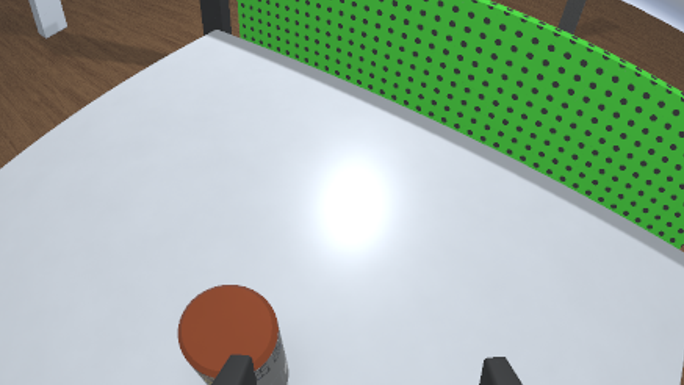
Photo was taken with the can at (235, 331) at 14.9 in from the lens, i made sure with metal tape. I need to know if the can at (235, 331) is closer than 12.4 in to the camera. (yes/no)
no
